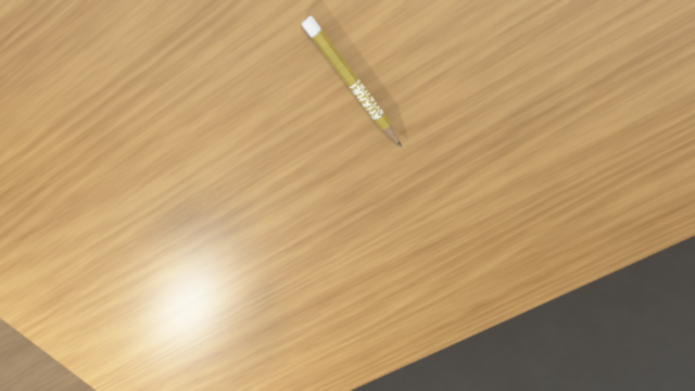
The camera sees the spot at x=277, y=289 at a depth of 46 cm.
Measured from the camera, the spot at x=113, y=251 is 43.4 cm away.
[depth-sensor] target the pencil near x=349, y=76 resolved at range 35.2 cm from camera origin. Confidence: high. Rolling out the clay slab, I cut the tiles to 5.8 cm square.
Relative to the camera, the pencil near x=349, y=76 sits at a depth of 35.2 cm.
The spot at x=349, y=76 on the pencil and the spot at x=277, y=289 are 23.4 cm apart.
